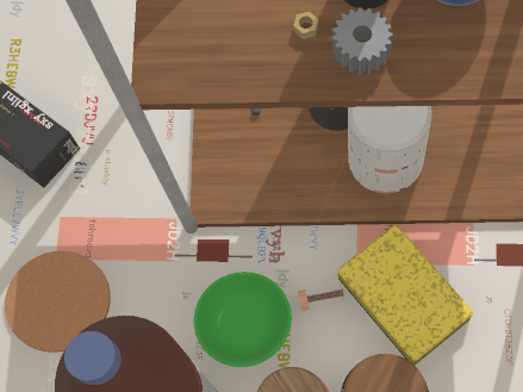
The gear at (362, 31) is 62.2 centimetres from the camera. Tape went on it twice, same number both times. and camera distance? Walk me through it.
Distance = 62.2 cm, as given
There's nothing to calculate: the depth is 62.2 cm.
